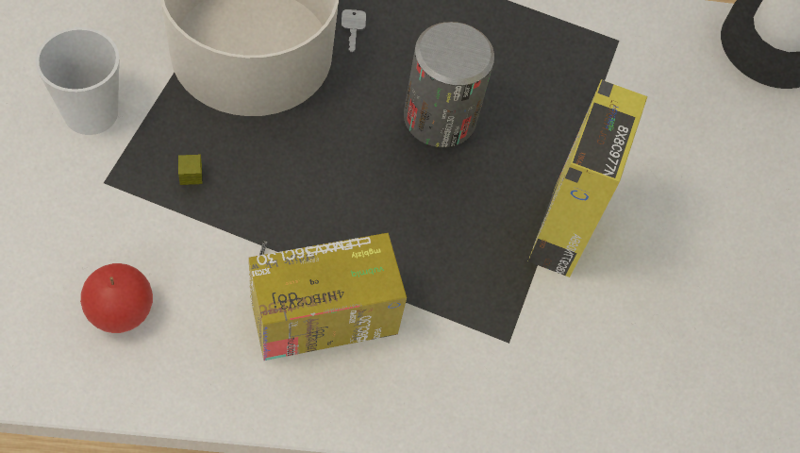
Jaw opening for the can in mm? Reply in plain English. It's about 70 mm across.
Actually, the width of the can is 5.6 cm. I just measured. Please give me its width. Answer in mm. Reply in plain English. 56 mm wide.
